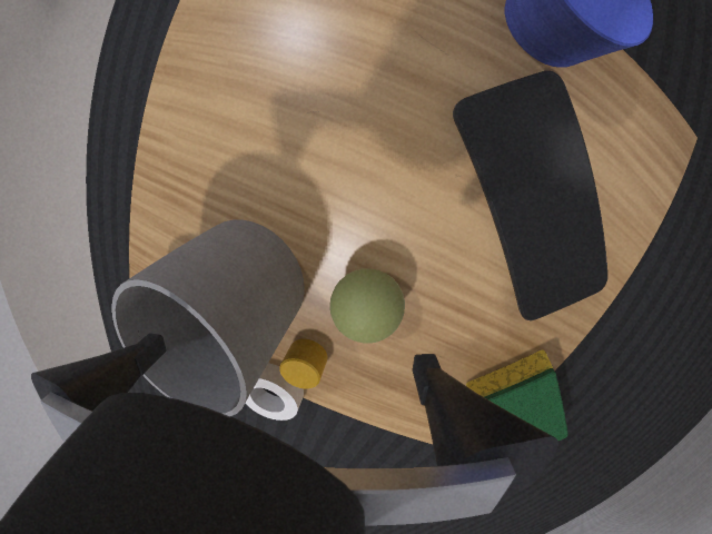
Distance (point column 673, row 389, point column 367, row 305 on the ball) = 38.9 cm
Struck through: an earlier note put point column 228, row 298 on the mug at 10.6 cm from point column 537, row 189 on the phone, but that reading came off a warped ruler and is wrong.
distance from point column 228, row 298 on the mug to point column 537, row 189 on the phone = 16.5 cm
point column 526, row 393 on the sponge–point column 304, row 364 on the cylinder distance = 15.8 cm
